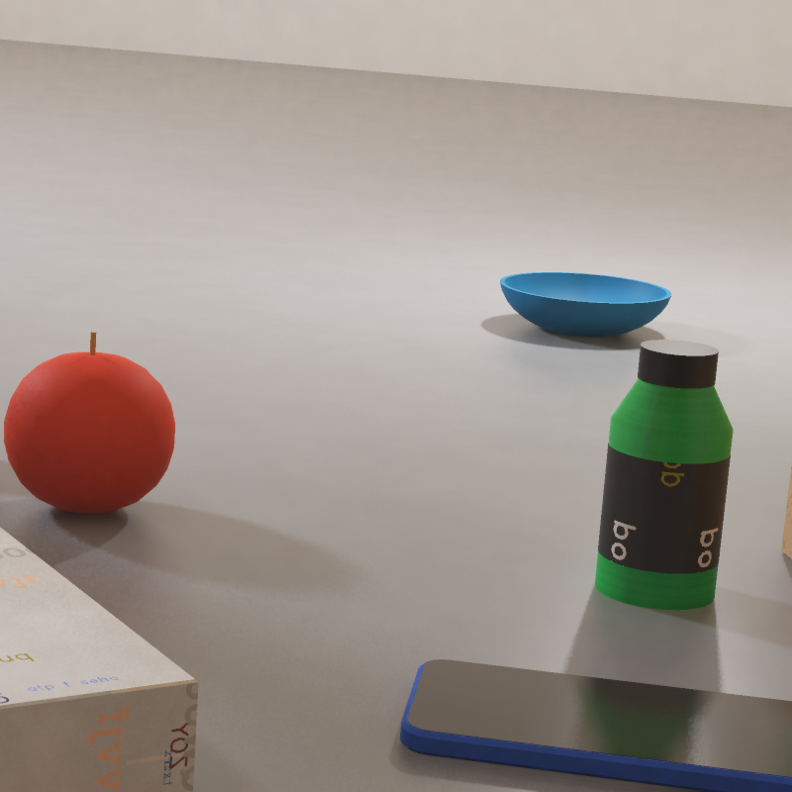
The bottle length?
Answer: 4.2 inches
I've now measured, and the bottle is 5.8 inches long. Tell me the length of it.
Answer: 5.8 inches
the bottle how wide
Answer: 2.5 inches
